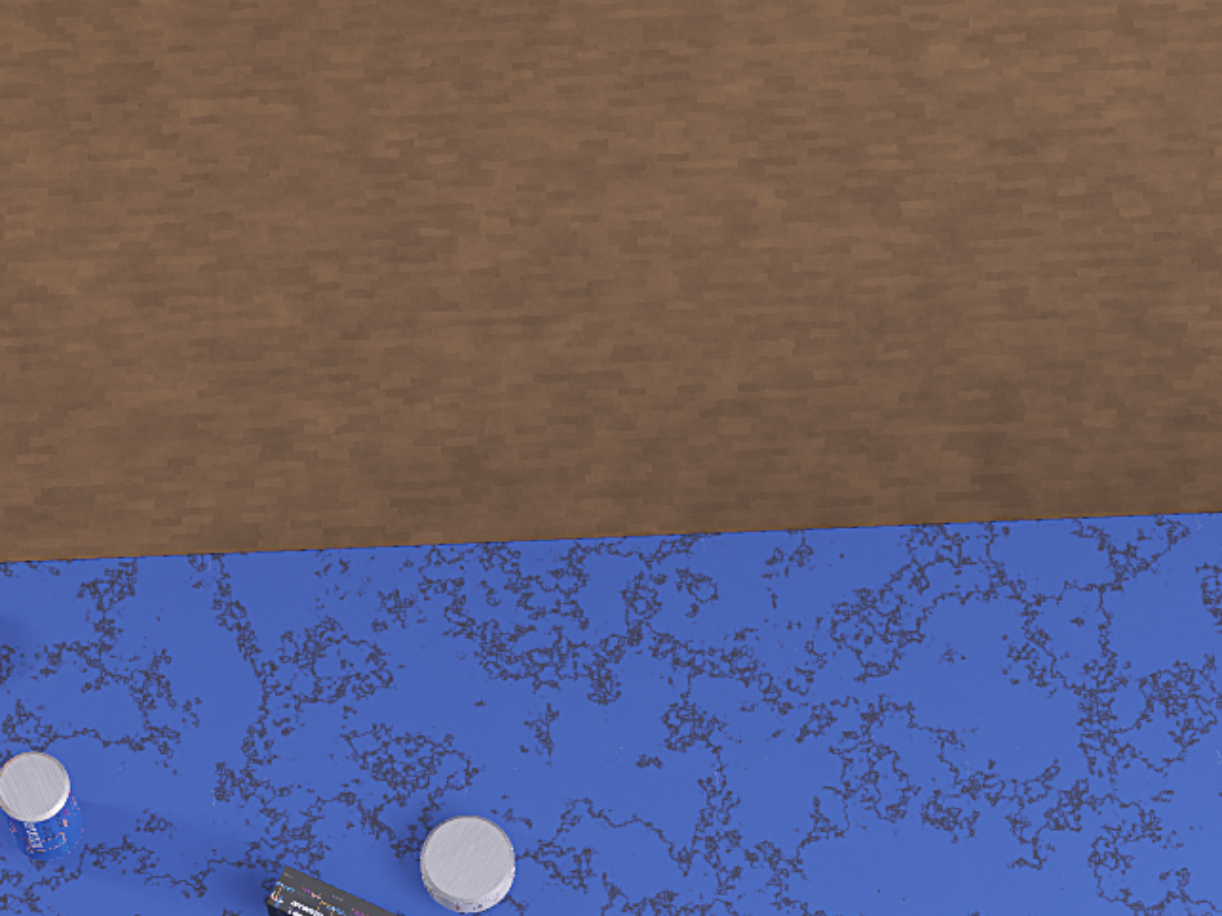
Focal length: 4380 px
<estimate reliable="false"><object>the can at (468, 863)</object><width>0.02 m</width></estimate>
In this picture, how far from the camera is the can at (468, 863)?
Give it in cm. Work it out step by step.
Real size ≈ 8.4 cm
Endpoints: (420, 863), (514, 863)
Size in the image = 514 - 420 = 94 px
Depth = focal length · real size / size in the image = 4380 · 8.4 / 94 = 391.4 cm
